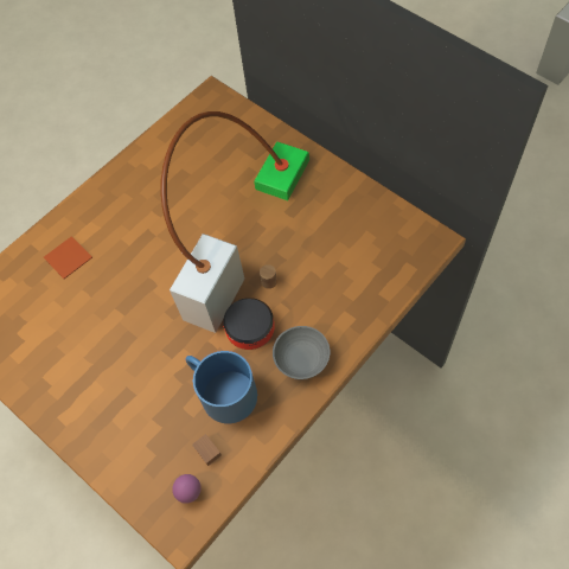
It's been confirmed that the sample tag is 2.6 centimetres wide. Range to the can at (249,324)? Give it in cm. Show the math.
Actual size ≈ 8.1 cm
Opposite edges: (226, 329), (273, 317)
Size in pixels = √((273 − 226)² + (329 − 317)²) = 49 px
Focal length ≈ 710 px
Distance = focal length × actual size / size in pixels = 710 × 8.1 / 49 = 117.4 cm
